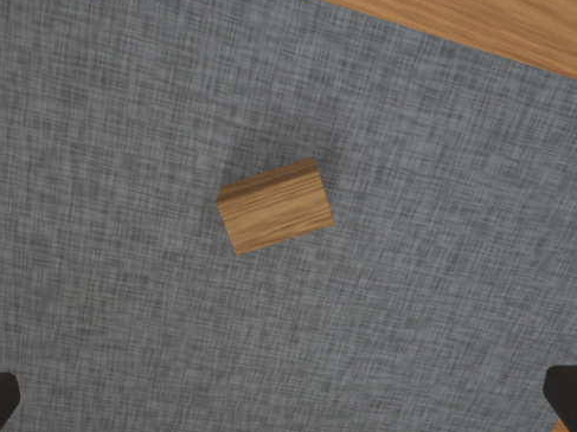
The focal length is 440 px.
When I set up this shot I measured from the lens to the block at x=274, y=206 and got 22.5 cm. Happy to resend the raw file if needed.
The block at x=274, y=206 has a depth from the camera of 22.5 cm.
